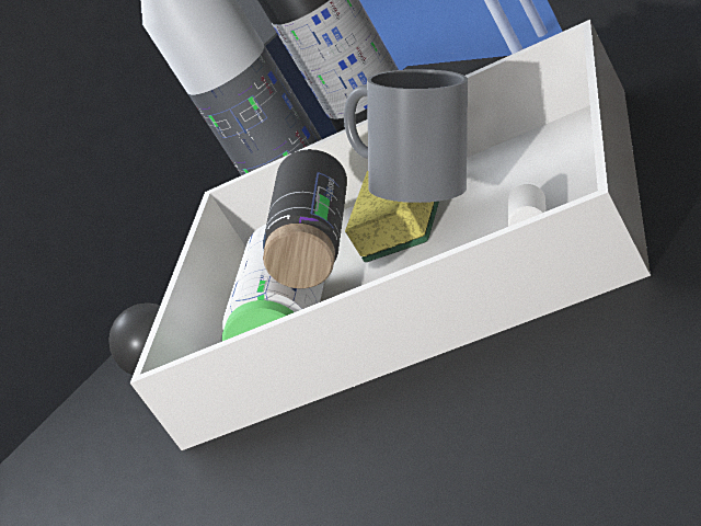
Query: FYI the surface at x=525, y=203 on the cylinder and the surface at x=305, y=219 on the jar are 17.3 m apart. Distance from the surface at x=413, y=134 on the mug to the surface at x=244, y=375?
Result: Approximately 23.6 cm
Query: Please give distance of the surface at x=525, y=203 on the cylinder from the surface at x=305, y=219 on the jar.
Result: That 17.3 m doesn't fit this picture. I'd estimate 17.3 cm.
